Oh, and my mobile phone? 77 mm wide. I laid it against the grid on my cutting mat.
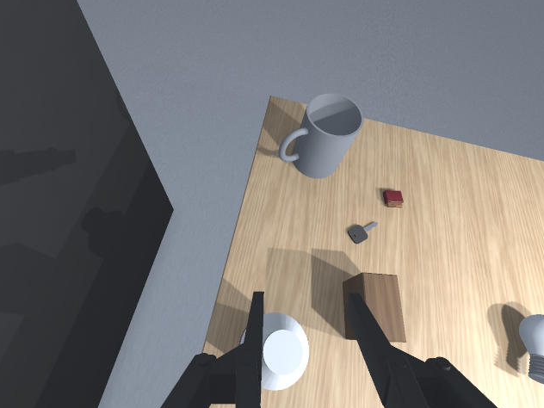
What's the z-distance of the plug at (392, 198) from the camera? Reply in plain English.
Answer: It's 443 mm away.
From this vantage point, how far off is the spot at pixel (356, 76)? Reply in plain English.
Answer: Close to 1656 mm.
